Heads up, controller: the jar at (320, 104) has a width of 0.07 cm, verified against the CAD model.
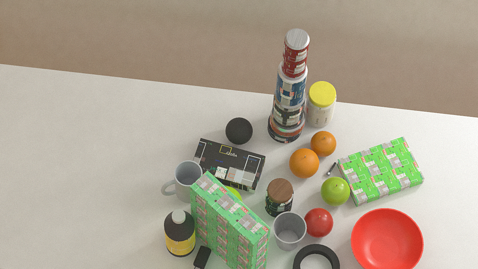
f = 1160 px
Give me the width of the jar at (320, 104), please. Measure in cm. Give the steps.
0.07 cm can't be right, so I'll go by the picture.
Distance from the camera ≈ 276.0 cm
Edge pixels: (305, 101), (334, 107)
Apparent size = √((334 − 305)² + (107 − 101)²) = 30 px
Actual size = distance from the camera × apparent size ÷ focal length = 276.0 × 30 ÷ 1160 = 7.1 cm
